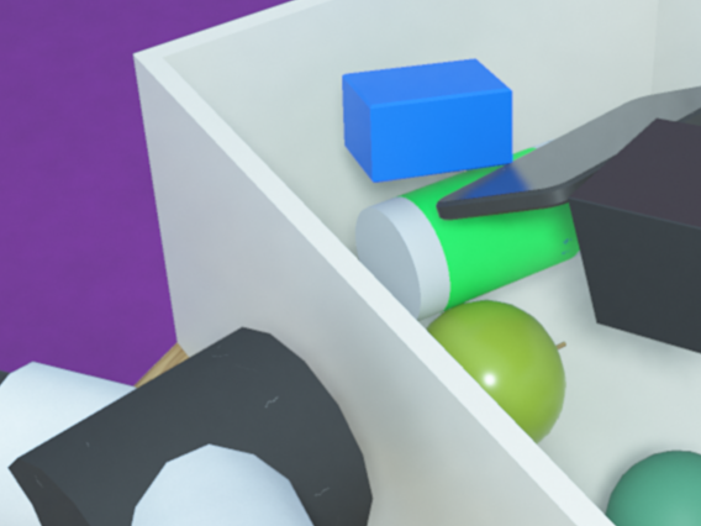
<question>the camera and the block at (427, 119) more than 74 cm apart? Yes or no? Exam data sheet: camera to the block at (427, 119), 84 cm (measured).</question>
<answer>Yes</answer>
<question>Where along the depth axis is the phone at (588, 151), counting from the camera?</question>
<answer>Around 83 cm</answer>
